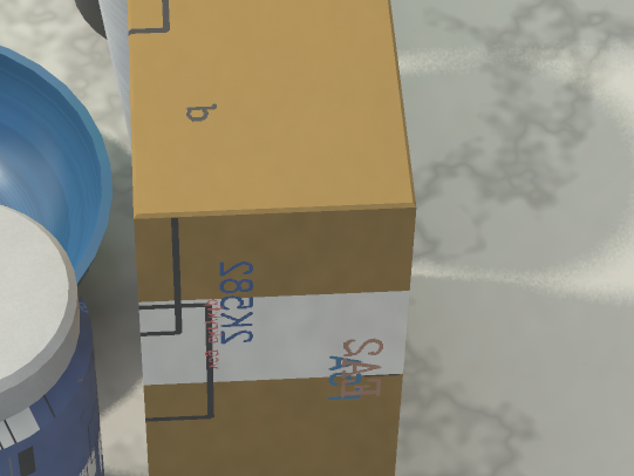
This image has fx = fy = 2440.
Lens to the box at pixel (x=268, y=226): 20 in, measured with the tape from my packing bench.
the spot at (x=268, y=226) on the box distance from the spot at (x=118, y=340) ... 6.3 in
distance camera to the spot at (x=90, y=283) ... 26.4 in
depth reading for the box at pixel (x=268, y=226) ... 20 in
